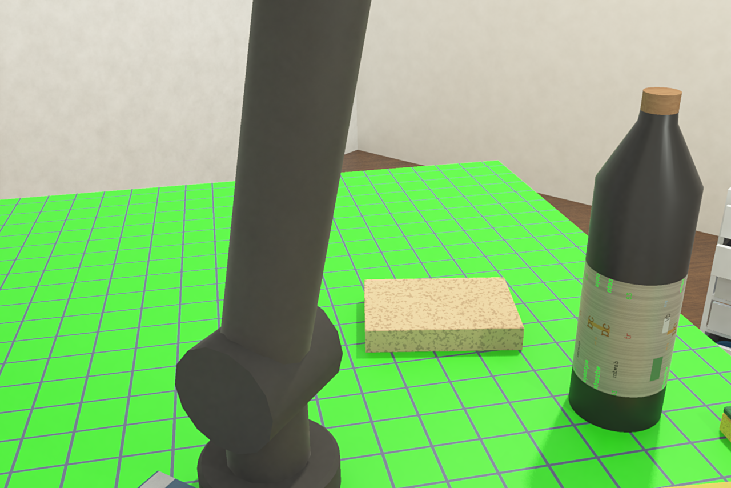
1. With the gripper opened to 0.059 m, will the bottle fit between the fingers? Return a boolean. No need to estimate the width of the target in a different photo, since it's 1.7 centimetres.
false
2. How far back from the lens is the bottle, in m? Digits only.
0.626
